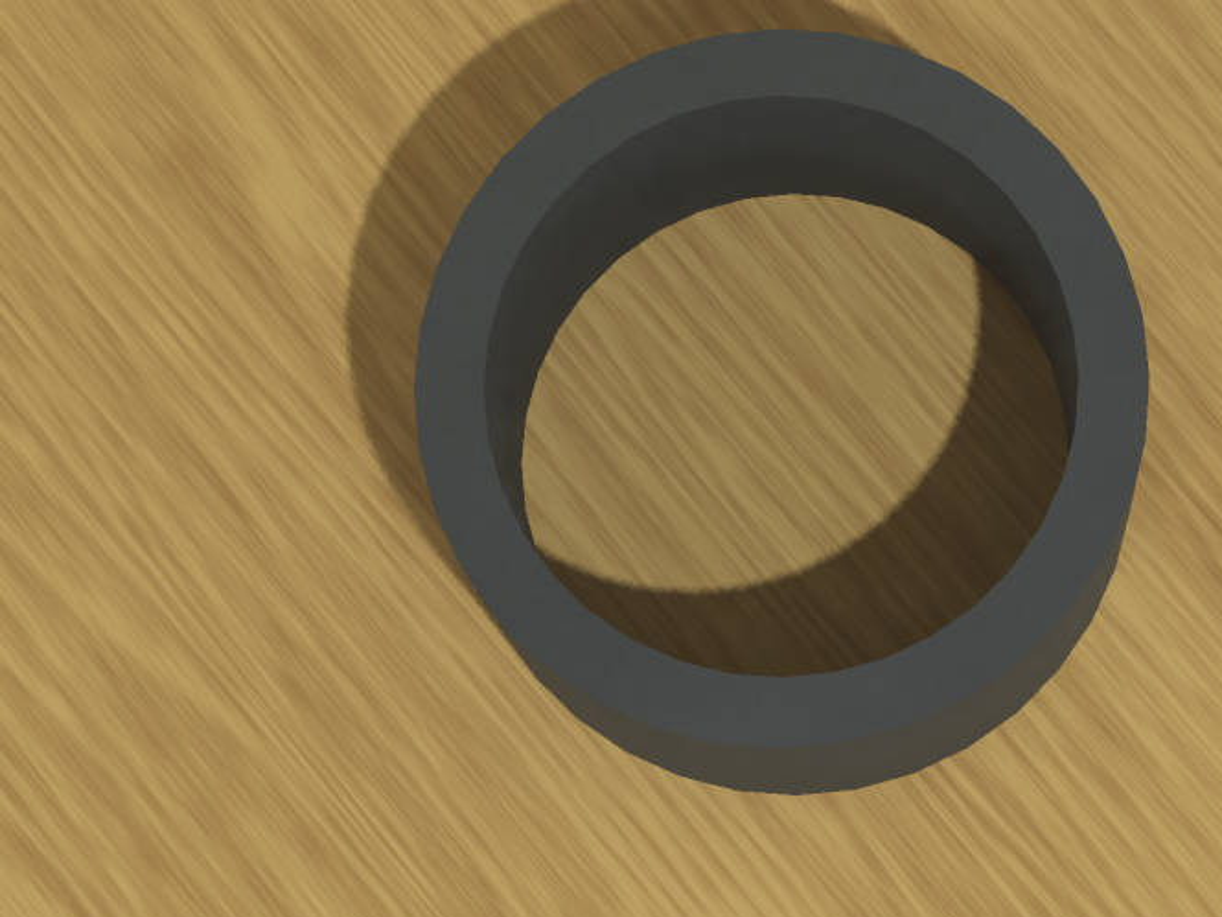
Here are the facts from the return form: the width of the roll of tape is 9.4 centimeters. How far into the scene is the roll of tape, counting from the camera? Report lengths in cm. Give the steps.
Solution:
Real size = 9.4 cm (as stated)
Edges: (421, 319), (1132, 497)
Size in pixels = sqrt((1132 - 421)^2 + (497 - 319)^2) = 733 px
Focal length ≈ 4170 px
Distance = focal length * real size / size in pixels = 4170 * 9.4 / 733 = 53.5 cm
